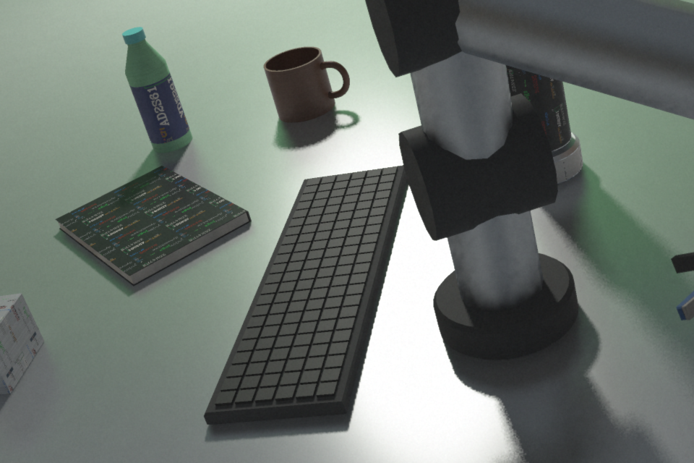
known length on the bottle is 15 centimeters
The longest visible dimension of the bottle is 15 centimeters.
